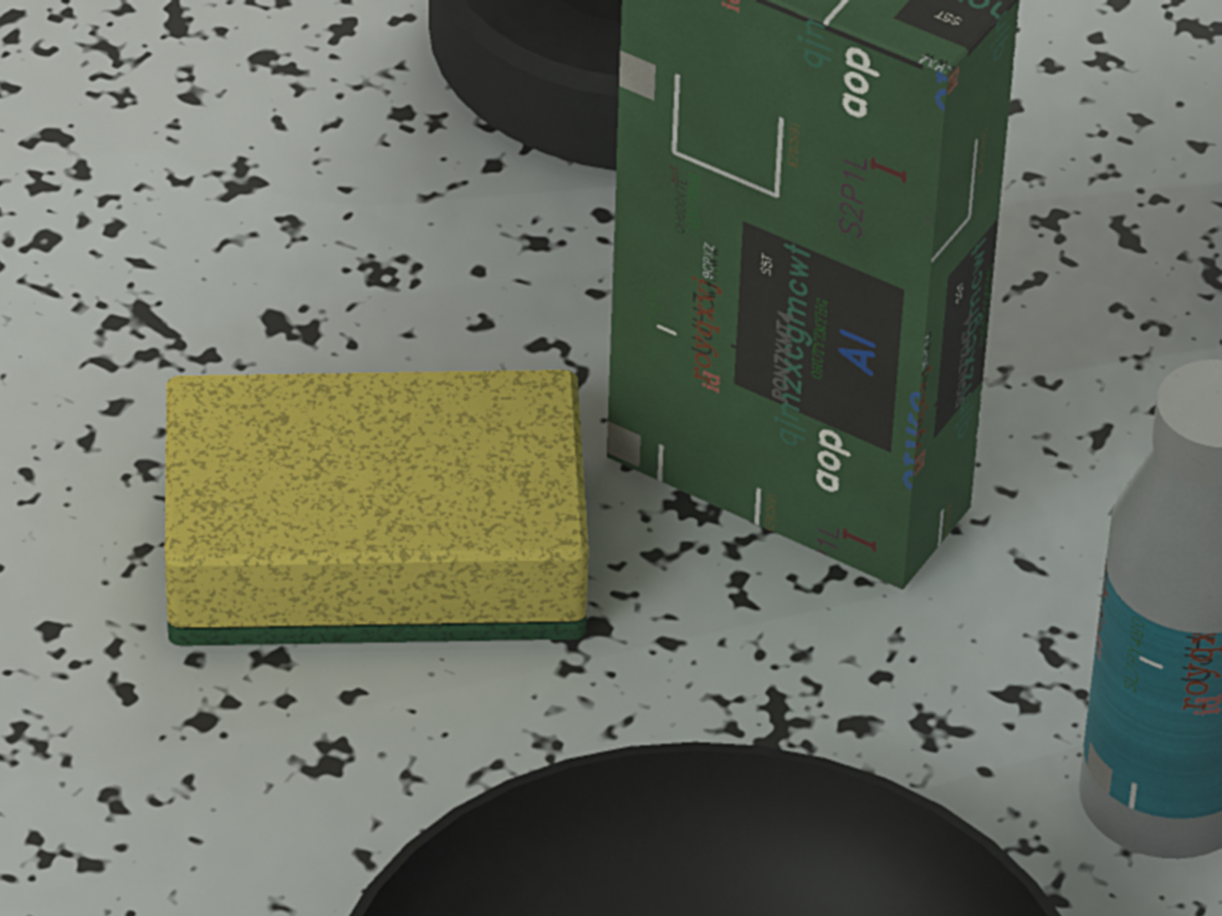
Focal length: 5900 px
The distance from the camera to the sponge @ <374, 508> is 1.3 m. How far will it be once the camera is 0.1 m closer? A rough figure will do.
1.2 m

